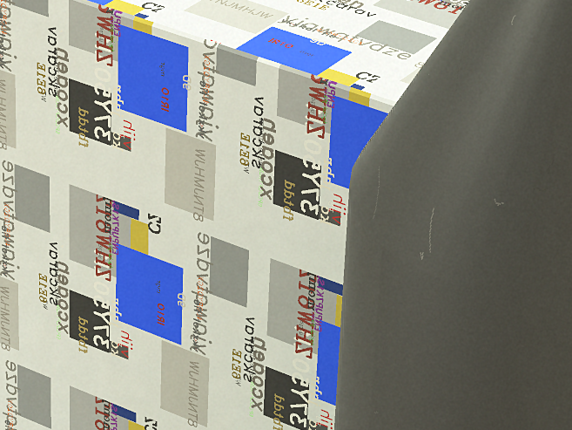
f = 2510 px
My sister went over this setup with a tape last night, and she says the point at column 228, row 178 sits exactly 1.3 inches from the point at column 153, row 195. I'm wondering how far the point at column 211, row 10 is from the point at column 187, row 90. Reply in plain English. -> The 3D distance between the point at column 187, row 90 and the point at column 211, row 10 comes to 1.1 inches.
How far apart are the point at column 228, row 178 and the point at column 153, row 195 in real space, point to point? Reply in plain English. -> The 3D distance between the point at column 228, row 178 and the point at column 153, row 195 comes to 1.3 inches.
